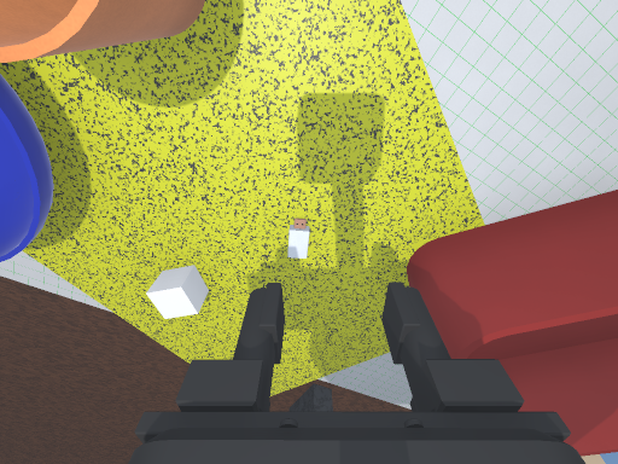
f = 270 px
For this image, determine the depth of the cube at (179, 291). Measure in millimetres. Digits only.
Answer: 187
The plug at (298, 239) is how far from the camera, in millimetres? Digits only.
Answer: 186
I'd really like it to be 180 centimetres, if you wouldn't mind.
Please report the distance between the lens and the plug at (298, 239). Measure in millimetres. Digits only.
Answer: 186
